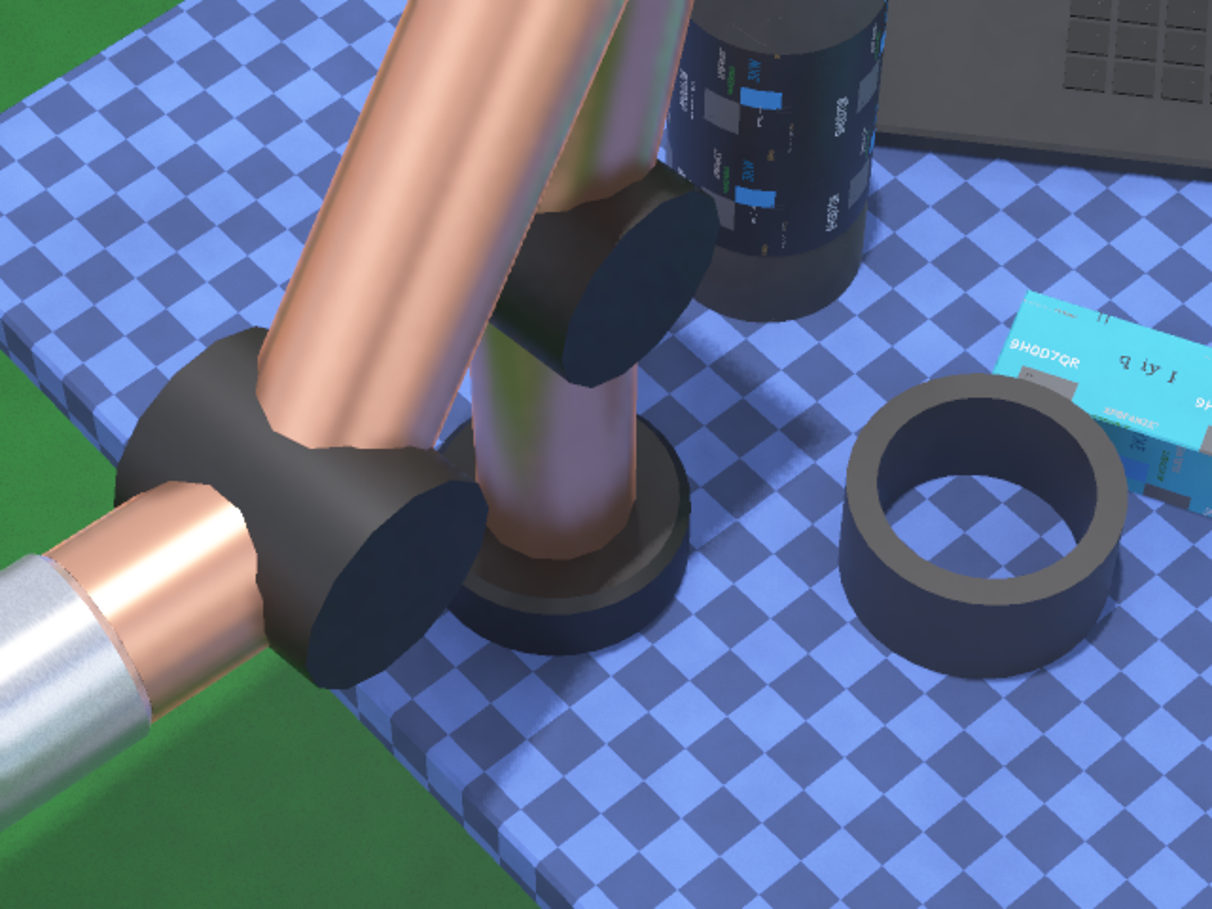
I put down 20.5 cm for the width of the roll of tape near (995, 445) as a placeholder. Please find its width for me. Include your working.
Distance ≈ 114.0 cm
Endpoints: (844, 495), (1116, 556)
Apparent span = √((1116 - 844)² + (556 - 495)²) = 279 px
Focal length ≈ 3330 px
Physical span = distance × apparent span / focal length = 114.0 × 279 / 3330 = 9.6 cm
